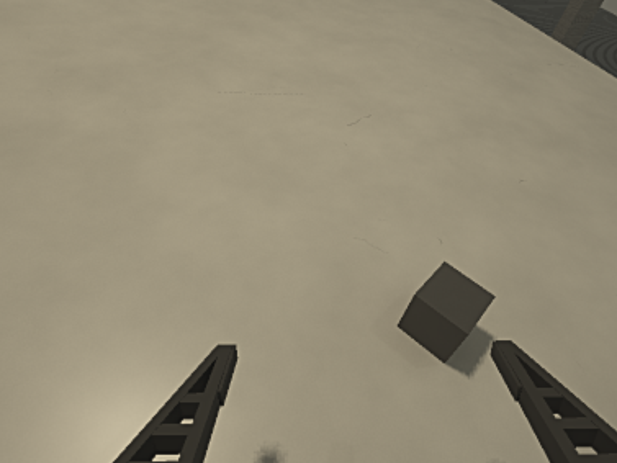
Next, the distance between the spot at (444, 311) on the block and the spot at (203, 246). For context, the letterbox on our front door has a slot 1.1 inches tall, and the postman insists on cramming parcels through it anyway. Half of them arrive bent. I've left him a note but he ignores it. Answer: about 5.1 inches
